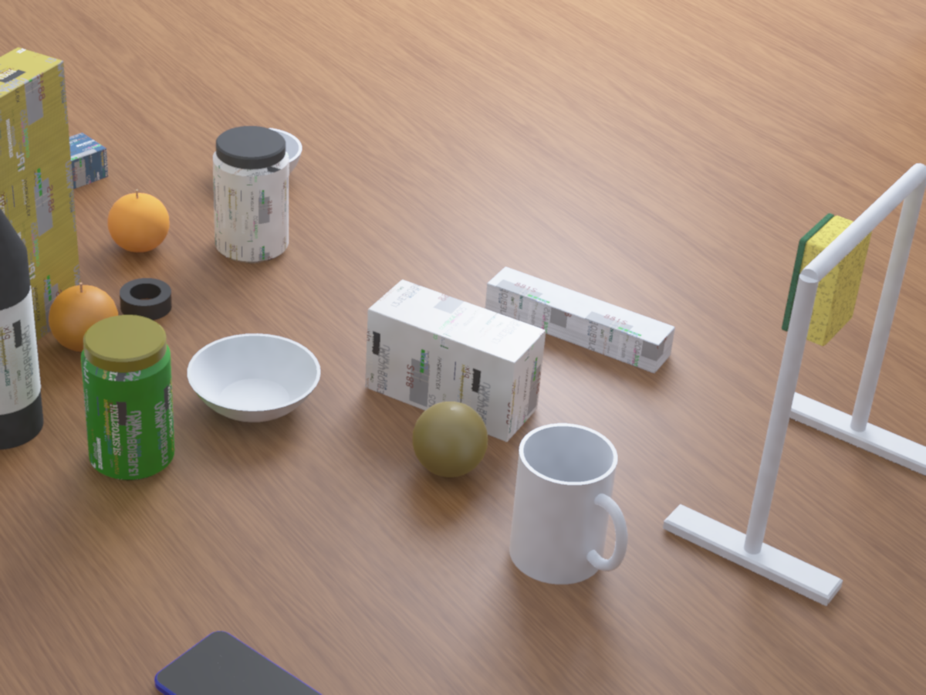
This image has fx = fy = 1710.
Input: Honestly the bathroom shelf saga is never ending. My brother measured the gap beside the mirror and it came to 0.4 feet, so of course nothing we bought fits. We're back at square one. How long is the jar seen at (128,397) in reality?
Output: about 0.5 feet
